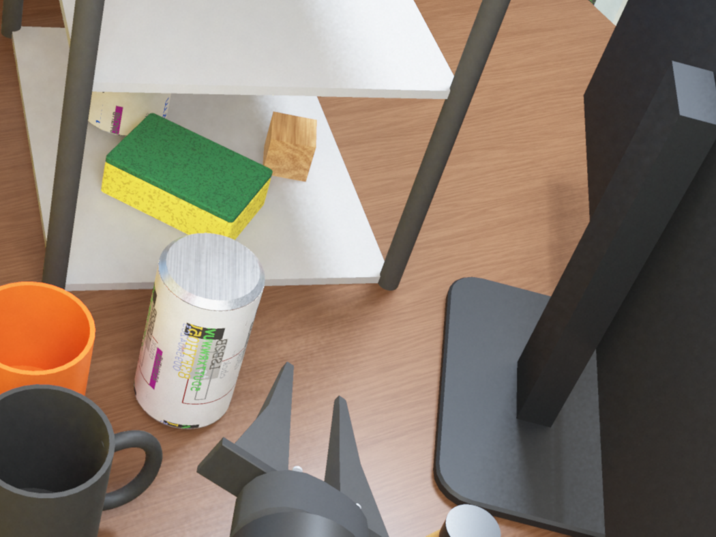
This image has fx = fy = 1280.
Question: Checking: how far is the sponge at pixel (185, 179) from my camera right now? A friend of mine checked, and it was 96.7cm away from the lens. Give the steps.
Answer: Distance from the camera = 96.7 cm (as stated)
So the depth is 96.7 cm.
